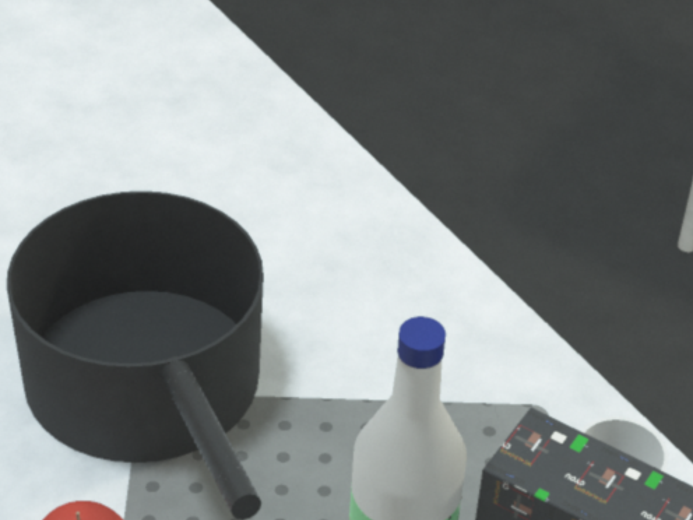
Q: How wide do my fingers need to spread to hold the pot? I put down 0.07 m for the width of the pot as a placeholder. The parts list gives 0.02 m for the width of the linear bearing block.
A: Approximately 0.19 m.
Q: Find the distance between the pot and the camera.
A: The camera is 1.49 m from the pot.
